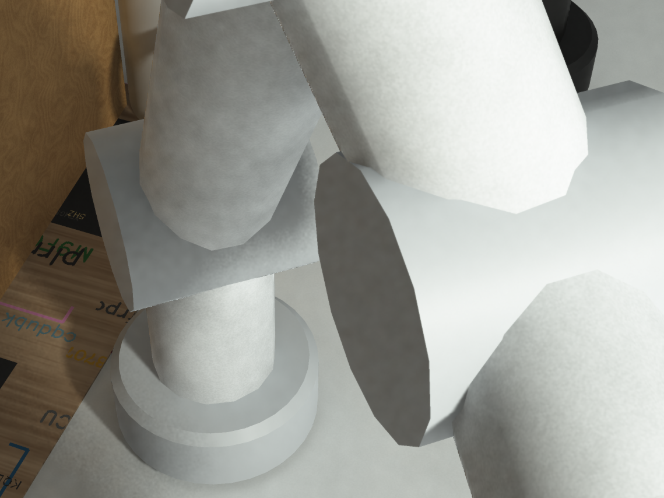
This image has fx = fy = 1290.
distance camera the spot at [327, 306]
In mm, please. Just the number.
613

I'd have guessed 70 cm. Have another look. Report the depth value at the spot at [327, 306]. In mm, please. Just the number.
613

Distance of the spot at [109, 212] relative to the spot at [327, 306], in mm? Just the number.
179

